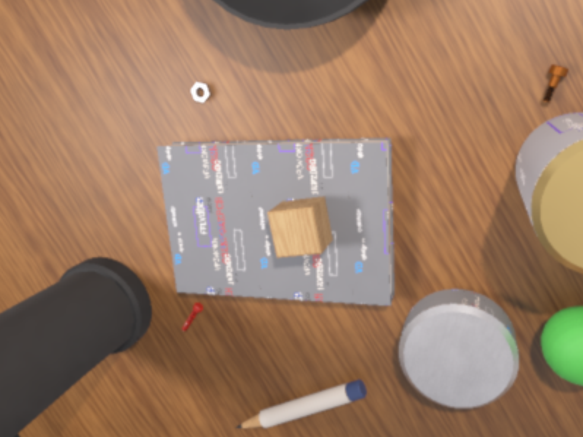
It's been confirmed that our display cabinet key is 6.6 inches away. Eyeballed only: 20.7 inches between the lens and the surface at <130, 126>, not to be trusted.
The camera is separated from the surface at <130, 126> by 17.6 inches.
